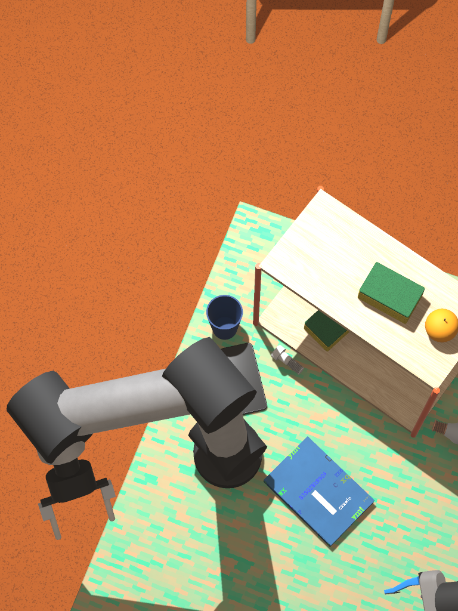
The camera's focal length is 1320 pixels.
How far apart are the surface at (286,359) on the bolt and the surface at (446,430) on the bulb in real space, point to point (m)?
approx 0.36 meters

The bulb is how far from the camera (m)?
Estimated at 2.66 meters.

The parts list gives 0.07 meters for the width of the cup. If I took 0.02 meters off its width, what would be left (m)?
Going by the figure you gave, it's 0.05 meters.

